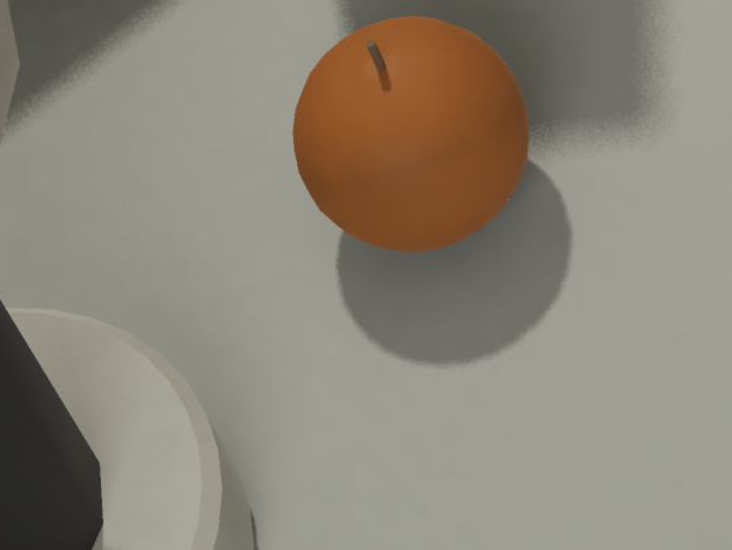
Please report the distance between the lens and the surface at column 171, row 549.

1.005 m

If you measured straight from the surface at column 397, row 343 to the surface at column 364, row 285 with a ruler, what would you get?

0.023 m

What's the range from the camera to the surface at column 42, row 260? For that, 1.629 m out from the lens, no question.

1.629 m

